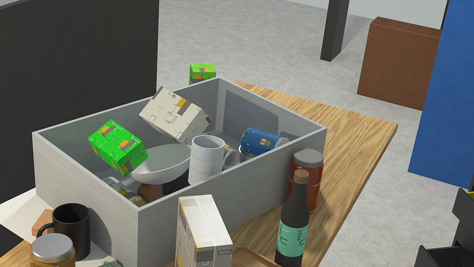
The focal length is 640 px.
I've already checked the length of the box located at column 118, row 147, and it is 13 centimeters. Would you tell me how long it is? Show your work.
Physical size ≈ 13.0 cm (as stated)
Answer: 13.0 cm
